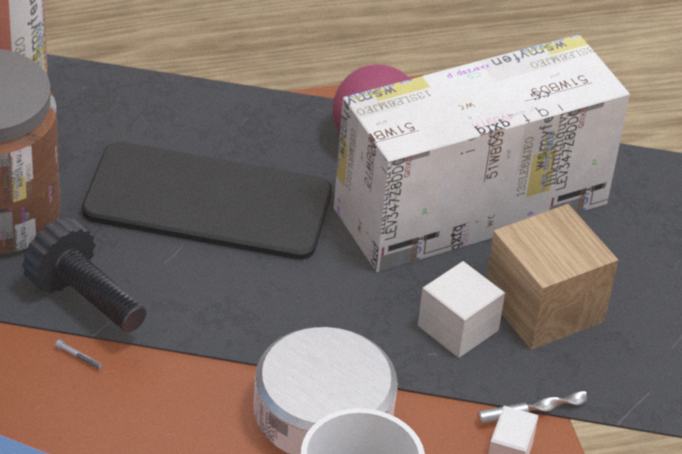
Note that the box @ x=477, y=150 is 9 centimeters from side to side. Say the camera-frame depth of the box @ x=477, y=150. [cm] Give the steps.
True size = 9.0 cm (your figure)
Edges: (458, 66), (501, 227)
Size in the image = sqrt((501 - 458)^2 + (227 - 66)^2) = 167 px
Focal length: about 2150 px
Depth = focal length * true size / size in the image = 2150 * 9.0 / 167 = 115.9 cm
